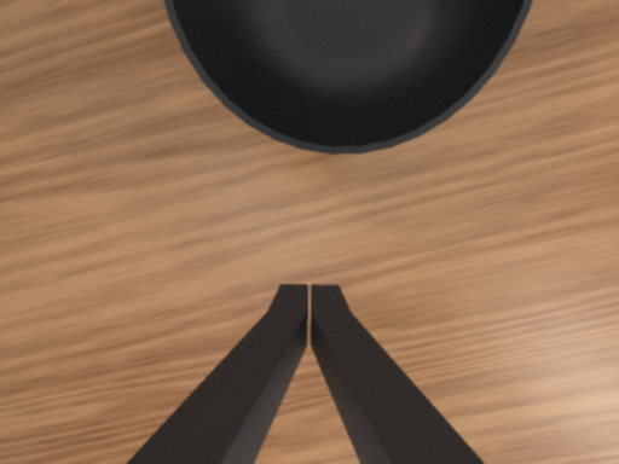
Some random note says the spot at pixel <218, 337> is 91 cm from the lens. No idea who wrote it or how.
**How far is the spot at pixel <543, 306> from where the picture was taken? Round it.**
22 cm from the camera.

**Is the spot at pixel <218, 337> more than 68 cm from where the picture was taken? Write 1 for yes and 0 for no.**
0

